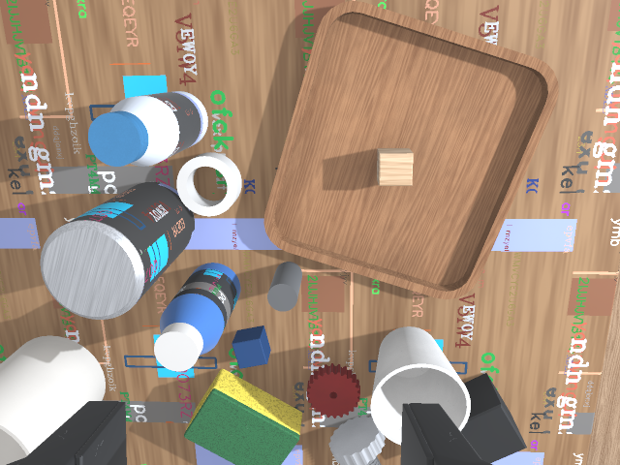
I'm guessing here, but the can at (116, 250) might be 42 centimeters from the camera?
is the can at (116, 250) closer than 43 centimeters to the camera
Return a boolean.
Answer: true
